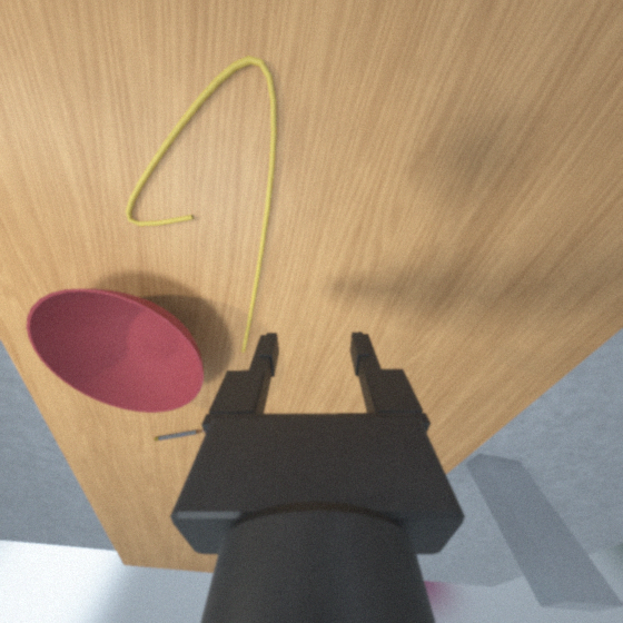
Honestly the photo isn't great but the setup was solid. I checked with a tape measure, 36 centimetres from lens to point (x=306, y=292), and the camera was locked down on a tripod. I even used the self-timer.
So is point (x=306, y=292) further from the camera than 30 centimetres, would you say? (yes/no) yes
